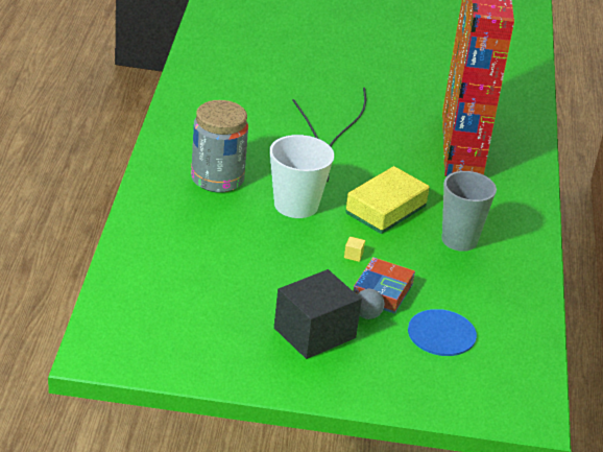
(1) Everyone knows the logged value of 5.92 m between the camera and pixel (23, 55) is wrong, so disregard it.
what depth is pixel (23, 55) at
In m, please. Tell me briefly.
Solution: Relative to the camera, pixel (23, 55) sits at a depth of 4.01 m.
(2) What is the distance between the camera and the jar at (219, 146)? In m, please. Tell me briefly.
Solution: The distance between the lens and the jar at (219, 146) is 2.1 m.
